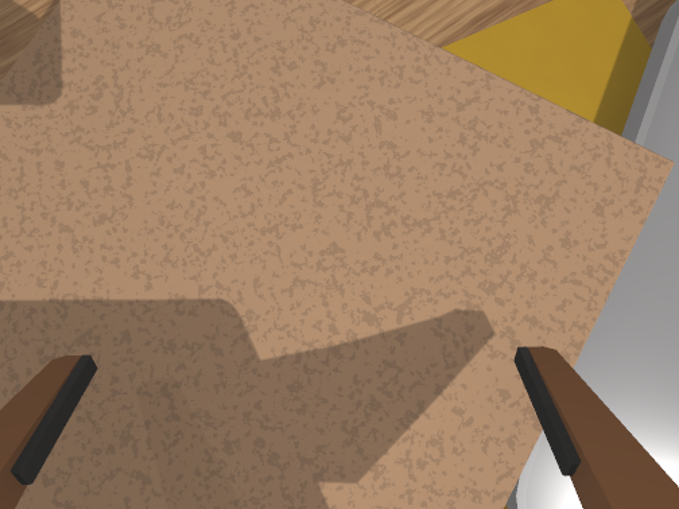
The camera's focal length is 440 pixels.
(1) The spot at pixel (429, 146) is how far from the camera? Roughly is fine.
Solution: 13 centimetres
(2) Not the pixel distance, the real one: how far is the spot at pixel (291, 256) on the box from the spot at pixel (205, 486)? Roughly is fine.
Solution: 6 centimetres
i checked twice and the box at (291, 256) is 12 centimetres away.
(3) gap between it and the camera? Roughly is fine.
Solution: 12 centimetres
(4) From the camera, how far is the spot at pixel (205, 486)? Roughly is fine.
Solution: 11 centimetres
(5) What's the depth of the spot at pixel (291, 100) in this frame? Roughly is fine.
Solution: 13 centimetres
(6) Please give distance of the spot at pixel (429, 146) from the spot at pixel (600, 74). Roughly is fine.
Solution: 15 centimetres
